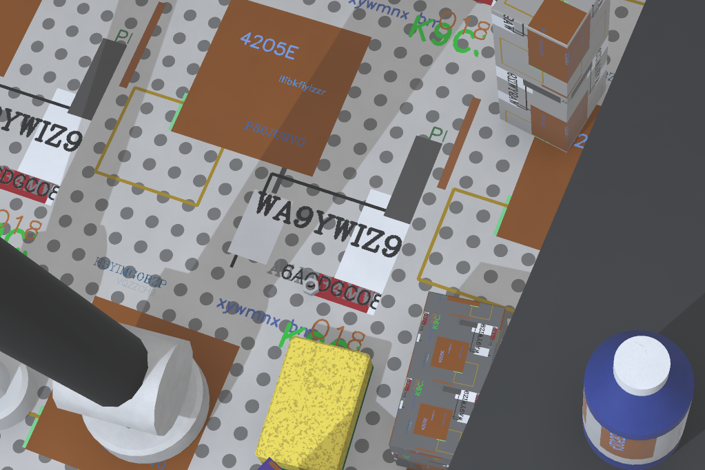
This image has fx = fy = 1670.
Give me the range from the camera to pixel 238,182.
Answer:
Around 1.471 metres.
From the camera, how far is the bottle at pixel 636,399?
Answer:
Roughly 0.904 metres.
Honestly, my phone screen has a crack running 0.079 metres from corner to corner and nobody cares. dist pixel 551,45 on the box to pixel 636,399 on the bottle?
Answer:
It's about 0.437 metres.
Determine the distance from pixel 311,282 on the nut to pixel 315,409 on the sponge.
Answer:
About 0.123 metres.
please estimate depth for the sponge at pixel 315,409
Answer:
Looks like 1.355 metres.
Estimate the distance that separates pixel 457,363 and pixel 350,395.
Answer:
About 0.098 metres apart.
